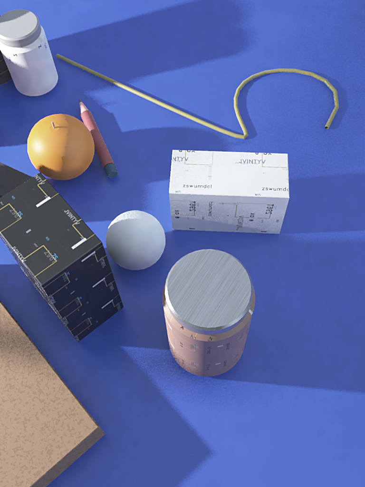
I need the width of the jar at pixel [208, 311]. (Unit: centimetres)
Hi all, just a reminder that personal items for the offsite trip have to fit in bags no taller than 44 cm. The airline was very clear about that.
7.8 cm
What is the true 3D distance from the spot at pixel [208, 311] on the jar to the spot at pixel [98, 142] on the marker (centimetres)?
33.6 cm
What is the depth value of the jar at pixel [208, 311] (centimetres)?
45.1 cm
